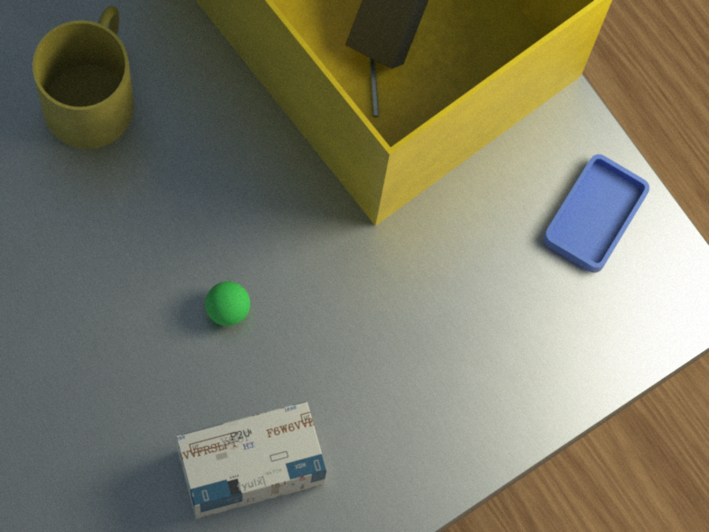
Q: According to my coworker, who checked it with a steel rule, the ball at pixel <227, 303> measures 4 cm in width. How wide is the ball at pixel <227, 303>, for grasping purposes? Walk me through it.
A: Physical size = 4.0 cm (given)
There's nothing to calculate: the width is 4.0 cm.
